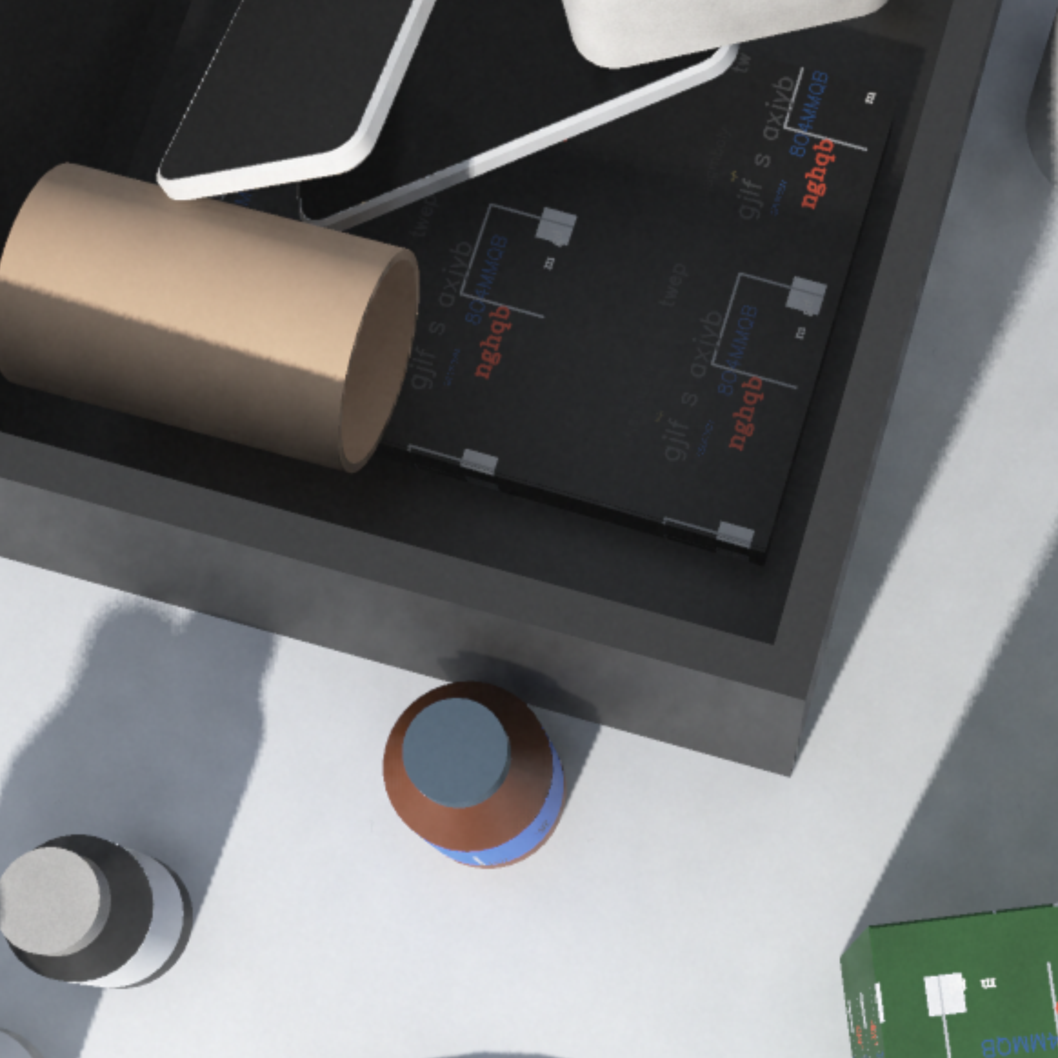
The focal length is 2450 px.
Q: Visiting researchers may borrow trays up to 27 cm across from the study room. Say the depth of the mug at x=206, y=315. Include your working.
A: True size ≈ 12.7 cm
Endpoints: (0, 262), (406, 368)
Size in pixels = √((406 - 0)² + (368 - 262)²) = 420 px
Distance = focal length · true size / size in pixels = 2450 · 12.7 / 420 = 74.1 cm
